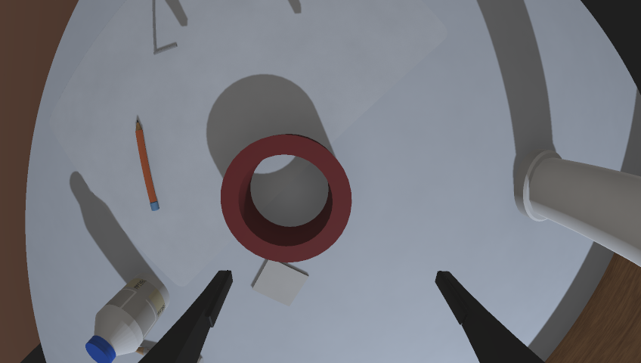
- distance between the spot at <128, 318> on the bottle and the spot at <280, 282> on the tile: 17cm
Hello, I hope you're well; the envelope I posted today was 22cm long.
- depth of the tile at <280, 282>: 28cm
